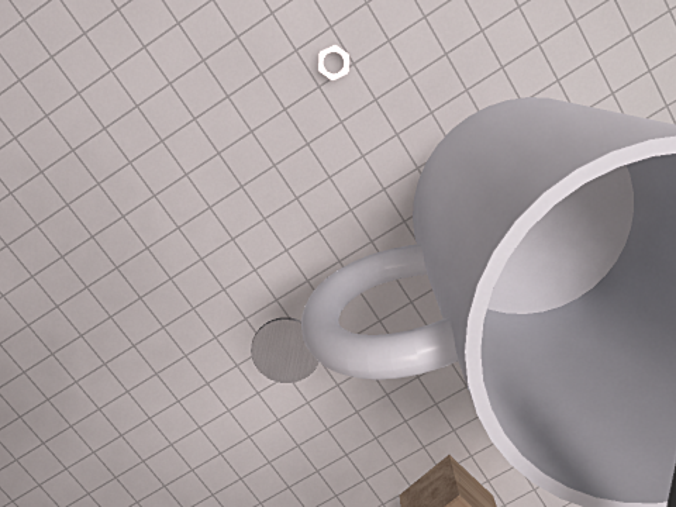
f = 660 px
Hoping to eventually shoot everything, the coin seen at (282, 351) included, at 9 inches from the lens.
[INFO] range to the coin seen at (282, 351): 9.6 inches.
